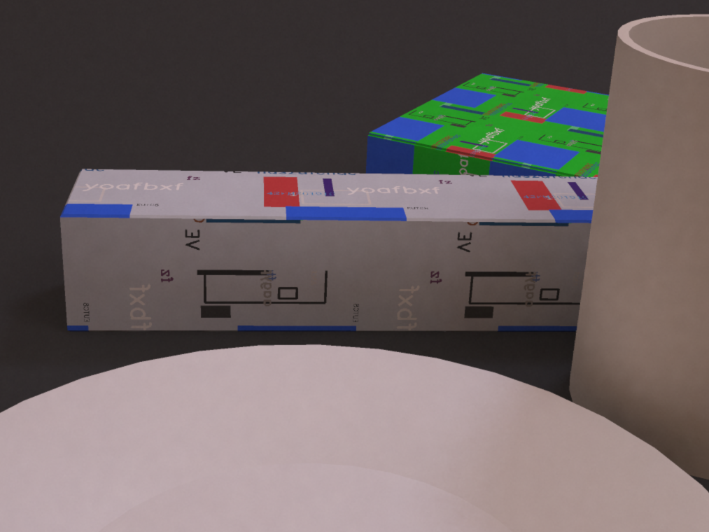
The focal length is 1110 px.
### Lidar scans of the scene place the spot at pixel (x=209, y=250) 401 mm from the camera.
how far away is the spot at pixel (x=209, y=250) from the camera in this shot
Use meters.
0.401 metres

